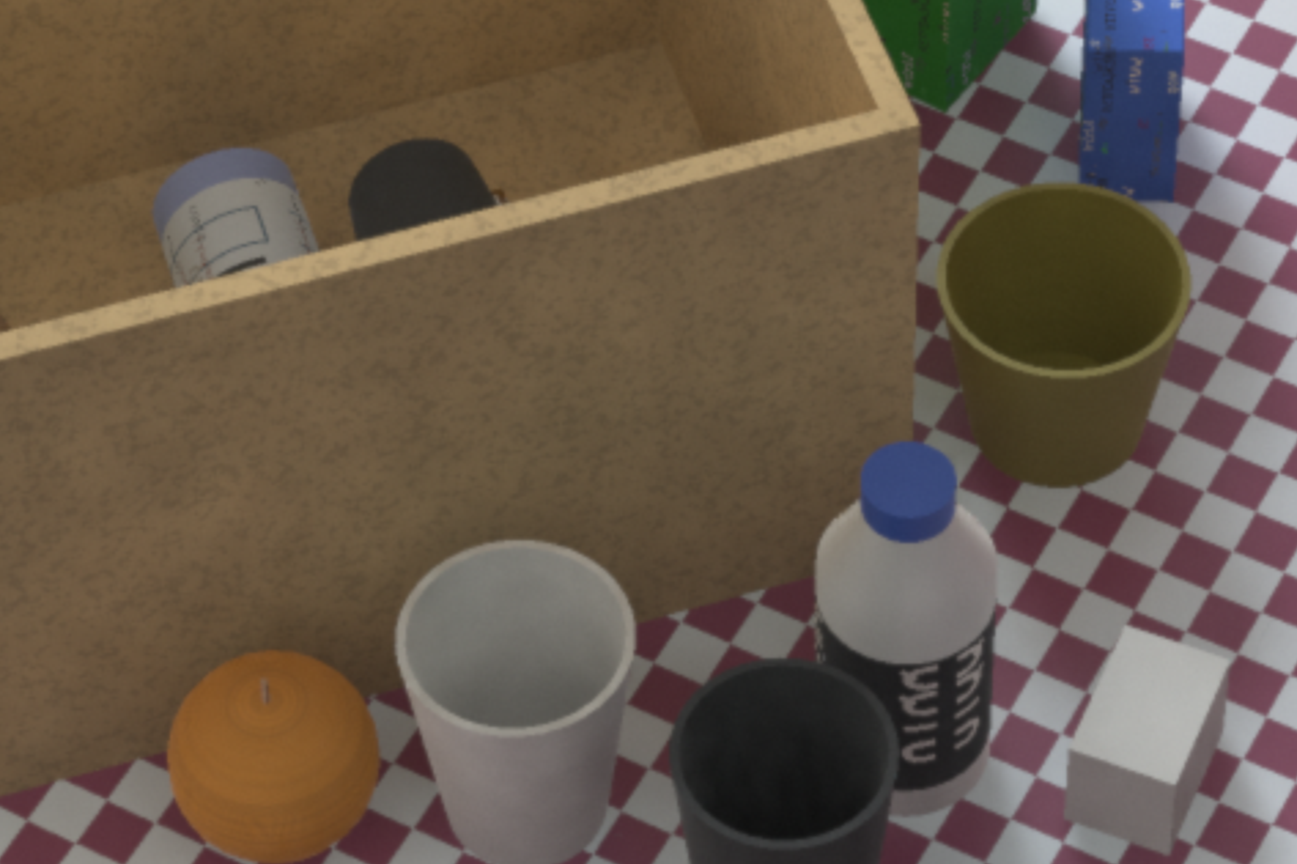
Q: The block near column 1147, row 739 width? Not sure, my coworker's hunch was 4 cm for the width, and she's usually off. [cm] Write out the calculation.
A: Depth ≈ 166.4 cm
Edges: (1085, 714), (1207, 763)
Apparent span = √((1207 − 1085)² + (763 − 714)²) = 131 px
Focal length ≈ 5150 px
Physical span = depth × apparent span / focal length = 166.4 × 131 / 5150 = 4.2 cm
